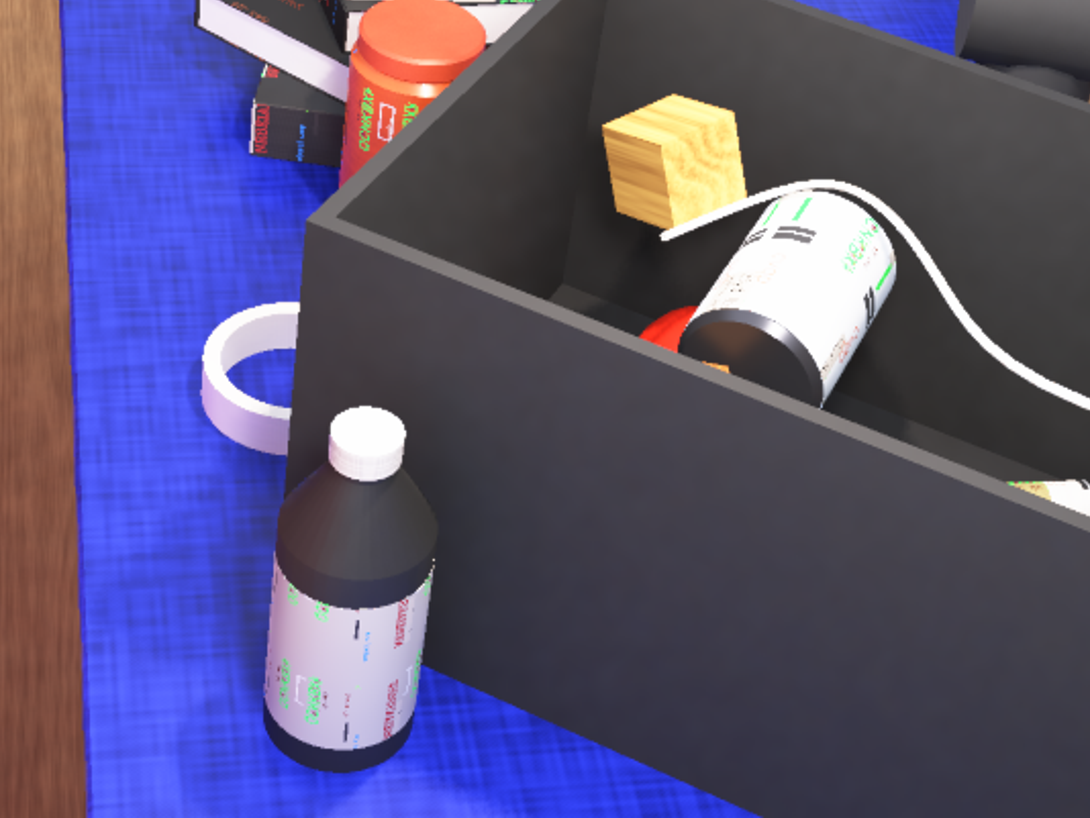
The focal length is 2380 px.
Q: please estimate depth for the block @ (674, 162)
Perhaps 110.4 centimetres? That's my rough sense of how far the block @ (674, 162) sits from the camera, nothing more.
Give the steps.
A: Actual size ≈ 6.3 cm
Edges: (612, 172), (738, 151)
Apparent size = sqrt((738 - 612)^2 + (172 - 151)^2) = 128 px
Distance from the camera = focal length * actual size / apparent size = 2380 * 6.3 / 128 = 117.1 cm
